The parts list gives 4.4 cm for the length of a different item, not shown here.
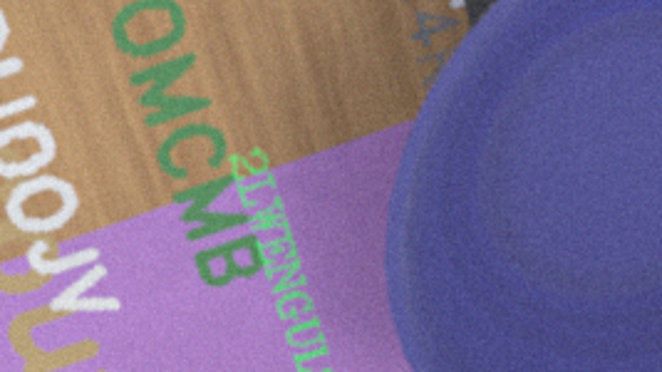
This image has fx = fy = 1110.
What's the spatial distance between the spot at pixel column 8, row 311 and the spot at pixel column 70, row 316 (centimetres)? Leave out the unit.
1.4
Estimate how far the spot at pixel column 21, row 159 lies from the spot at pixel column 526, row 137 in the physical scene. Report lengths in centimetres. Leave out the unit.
10.8
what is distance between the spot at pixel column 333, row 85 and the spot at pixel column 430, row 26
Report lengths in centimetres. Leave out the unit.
2.3
